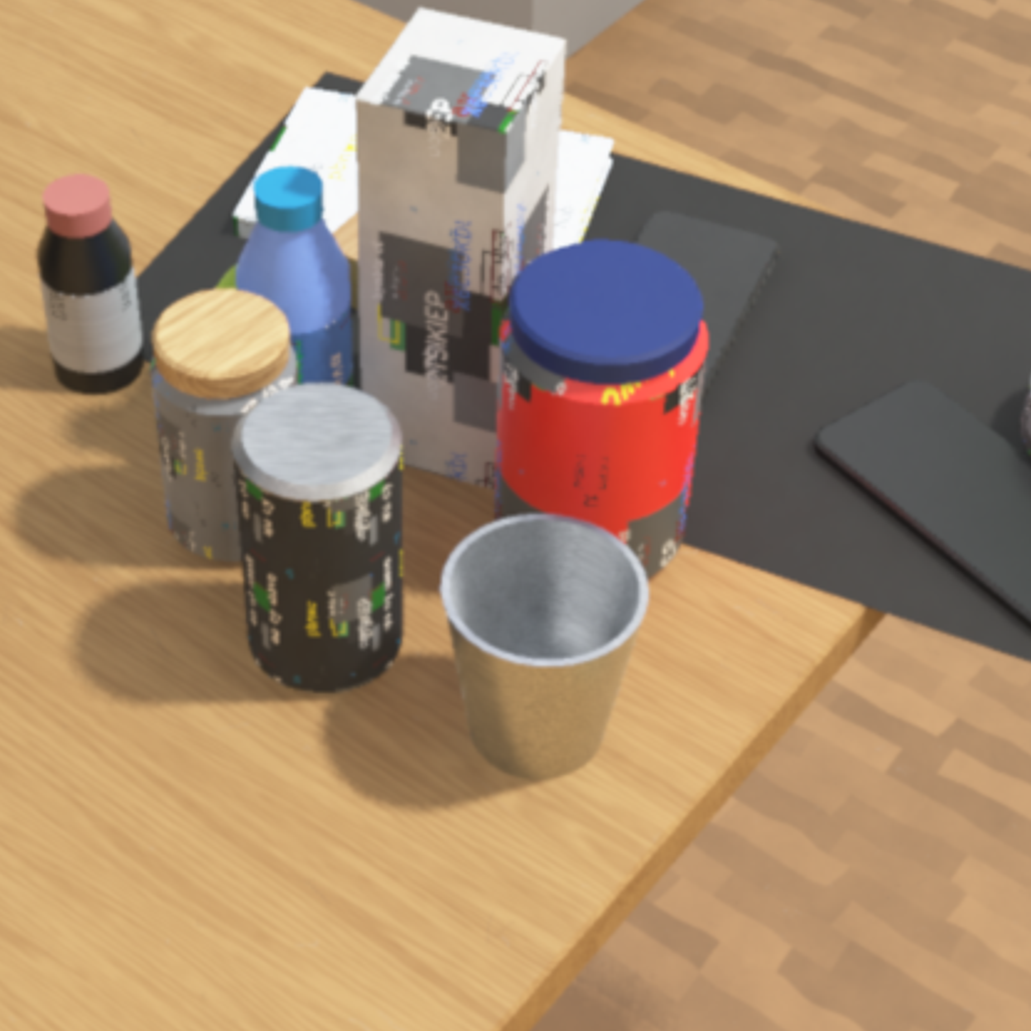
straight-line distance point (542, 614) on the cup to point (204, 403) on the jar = 16.4 cm
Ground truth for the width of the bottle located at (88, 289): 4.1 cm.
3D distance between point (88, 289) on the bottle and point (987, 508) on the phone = 42.1 cm
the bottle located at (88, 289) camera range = 101.5 cm
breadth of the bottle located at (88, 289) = 4.1 cm
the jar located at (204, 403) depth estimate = 91.4 cm
